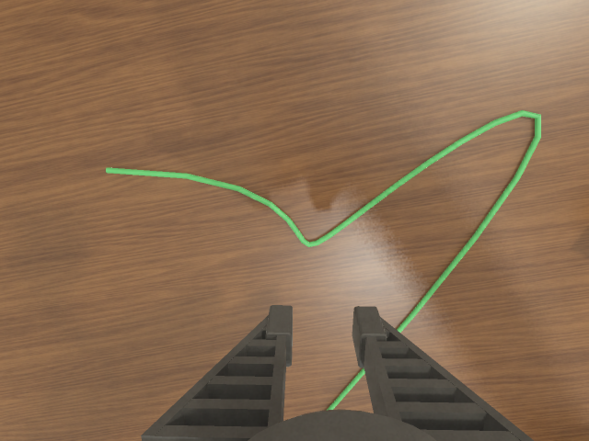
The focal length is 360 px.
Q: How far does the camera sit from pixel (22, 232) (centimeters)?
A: 23.2
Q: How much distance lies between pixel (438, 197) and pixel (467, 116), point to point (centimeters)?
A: 4.7
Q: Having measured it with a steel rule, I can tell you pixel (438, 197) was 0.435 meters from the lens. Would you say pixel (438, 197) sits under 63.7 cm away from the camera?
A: Yes
